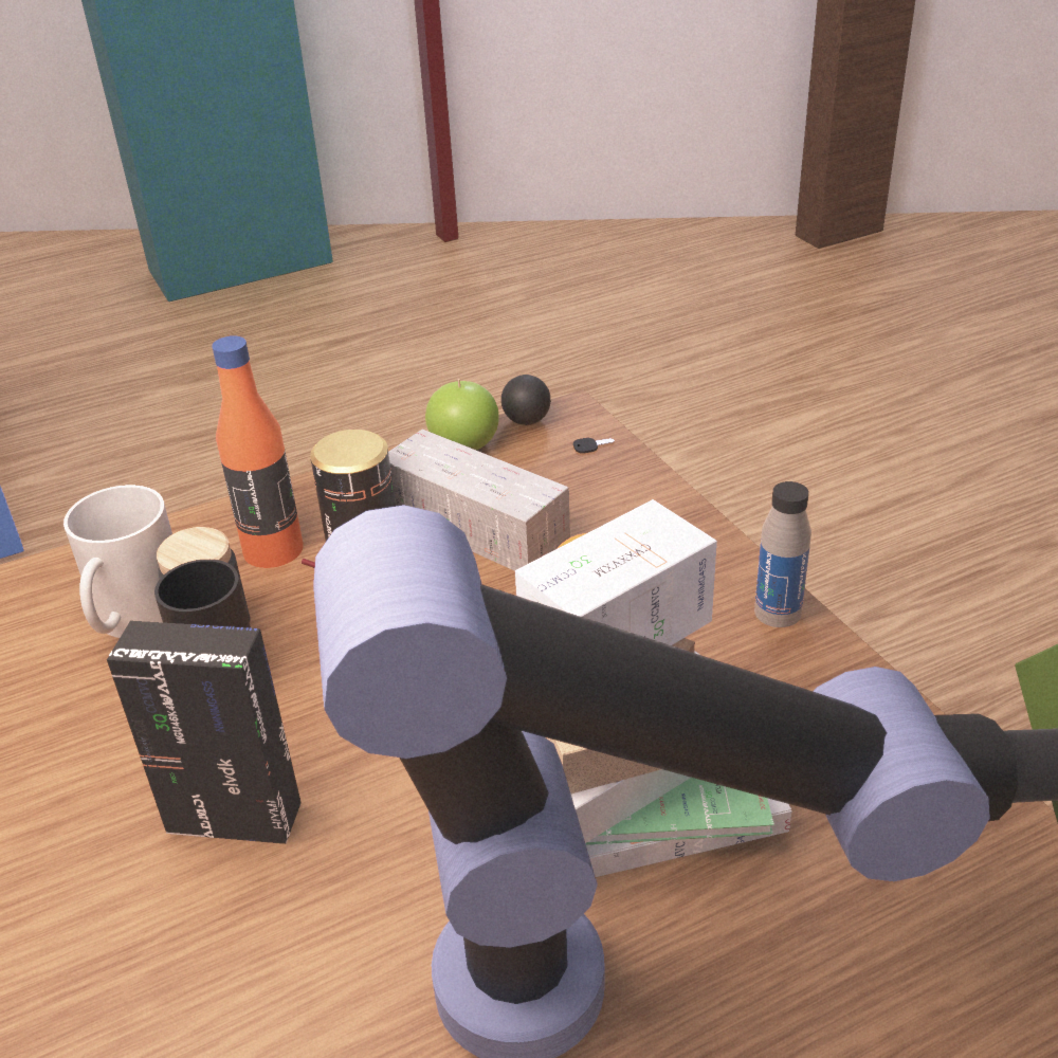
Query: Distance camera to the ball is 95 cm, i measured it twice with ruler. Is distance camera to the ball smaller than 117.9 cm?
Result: Yes
